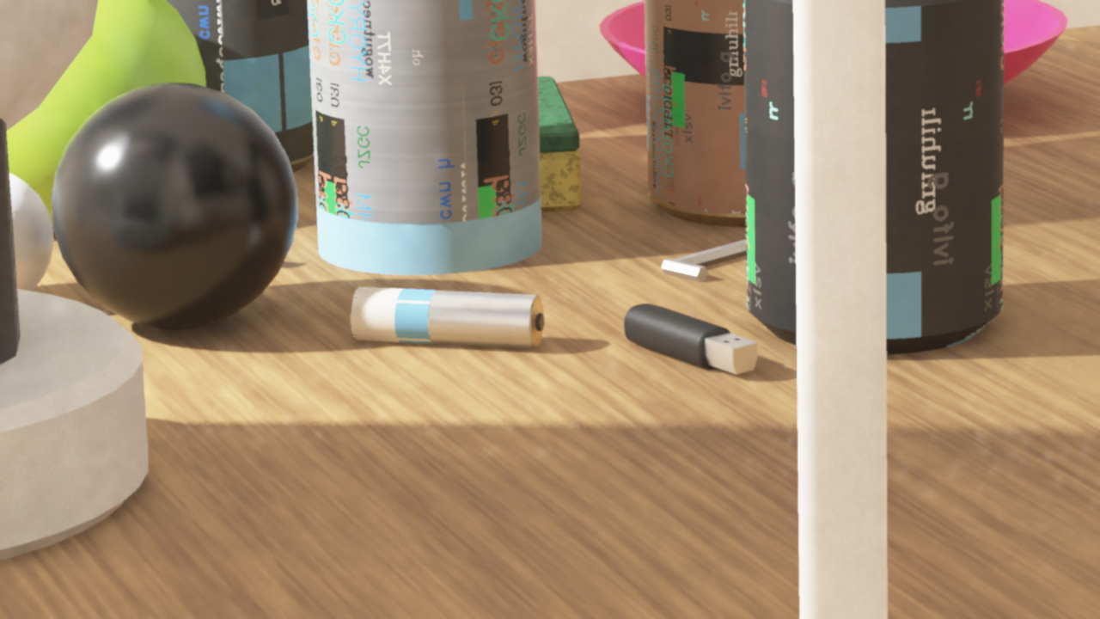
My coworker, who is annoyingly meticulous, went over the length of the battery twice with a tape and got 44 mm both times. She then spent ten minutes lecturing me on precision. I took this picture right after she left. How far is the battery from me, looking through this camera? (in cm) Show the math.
Physical size ≈ 4.4 cm (from the question)
Edge pixels: (350, 312), (544, 322)
Apparent size = √((544 - 350)² + (322 - 312)²) = 194 px
Focal length ≈ 3830 px
Depth = focal length × physical size / apparent size = 3830 × 4.4 / 194 = 86.9 cm
